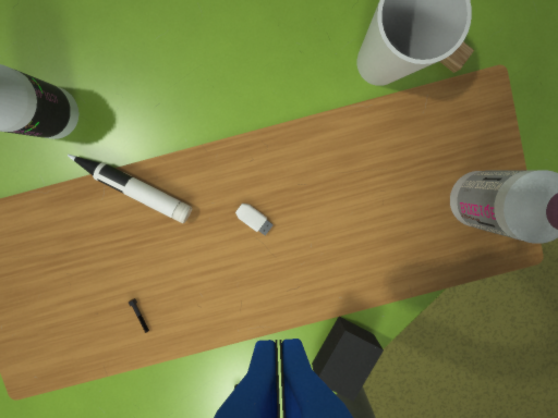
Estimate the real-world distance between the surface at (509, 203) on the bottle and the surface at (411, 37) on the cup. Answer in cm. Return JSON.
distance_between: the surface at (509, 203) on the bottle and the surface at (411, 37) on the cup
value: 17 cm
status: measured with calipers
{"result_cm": 17}
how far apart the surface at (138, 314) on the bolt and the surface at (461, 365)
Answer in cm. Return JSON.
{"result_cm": 125.1}
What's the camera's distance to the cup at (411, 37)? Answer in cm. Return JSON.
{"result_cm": 33}
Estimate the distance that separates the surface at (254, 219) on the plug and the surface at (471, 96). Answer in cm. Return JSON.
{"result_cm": 25.2}
